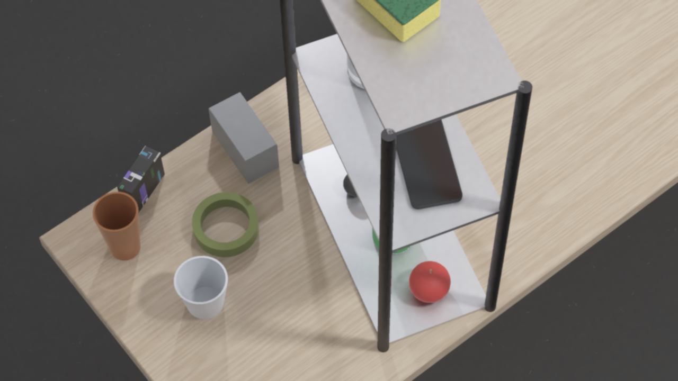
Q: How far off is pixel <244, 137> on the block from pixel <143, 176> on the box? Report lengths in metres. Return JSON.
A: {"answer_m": 0.17}
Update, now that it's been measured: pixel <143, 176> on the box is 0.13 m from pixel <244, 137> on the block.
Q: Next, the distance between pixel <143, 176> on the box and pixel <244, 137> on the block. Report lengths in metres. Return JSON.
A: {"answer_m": 0.13}
